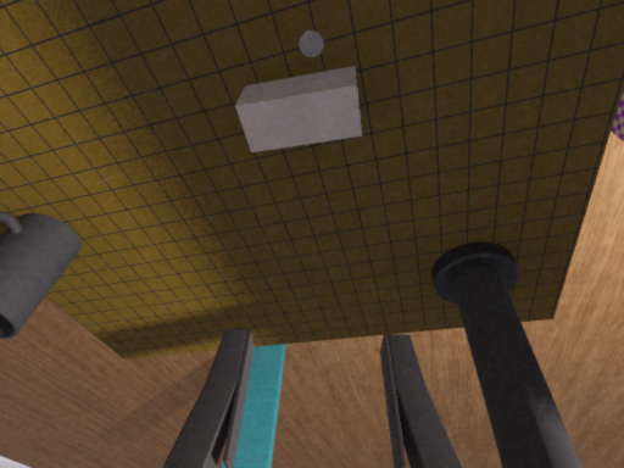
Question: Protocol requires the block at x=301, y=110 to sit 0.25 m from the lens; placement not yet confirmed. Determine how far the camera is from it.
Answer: 0.255 m

